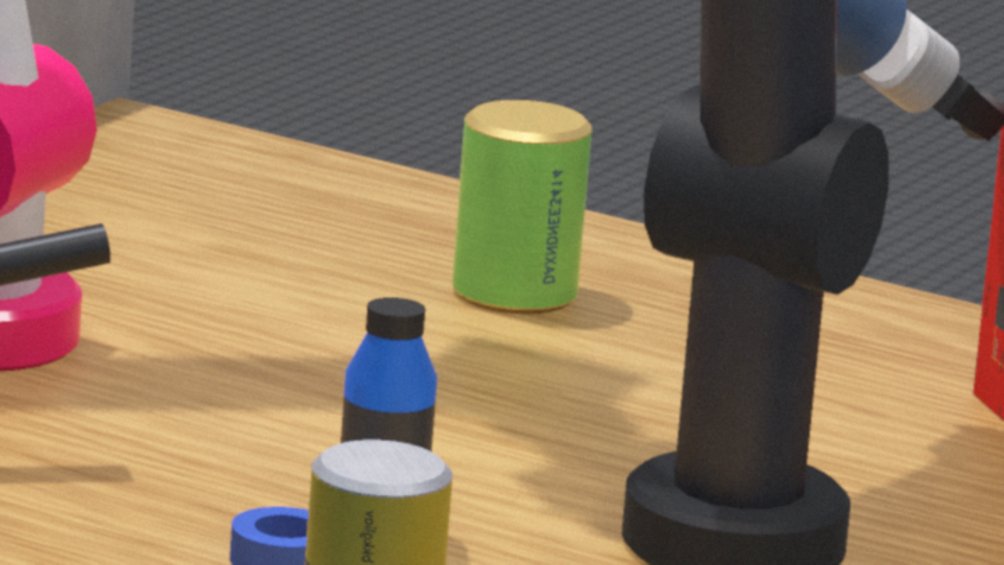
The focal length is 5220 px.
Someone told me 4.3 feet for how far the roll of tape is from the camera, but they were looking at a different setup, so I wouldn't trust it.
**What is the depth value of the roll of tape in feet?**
about 8.6 feet

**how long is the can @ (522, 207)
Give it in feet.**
about 0.4 feet

